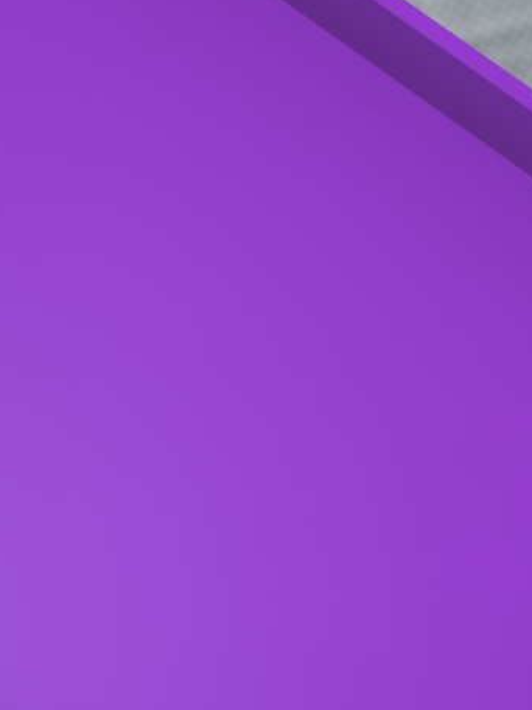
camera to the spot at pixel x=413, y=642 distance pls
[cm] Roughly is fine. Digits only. 22
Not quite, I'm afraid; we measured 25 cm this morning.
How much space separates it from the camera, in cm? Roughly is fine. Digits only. 25
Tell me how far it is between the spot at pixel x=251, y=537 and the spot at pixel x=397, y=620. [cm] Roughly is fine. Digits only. 3
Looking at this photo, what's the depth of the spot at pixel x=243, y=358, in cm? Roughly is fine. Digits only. 26
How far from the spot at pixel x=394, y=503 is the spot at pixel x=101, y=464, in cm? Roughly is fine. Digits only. 6
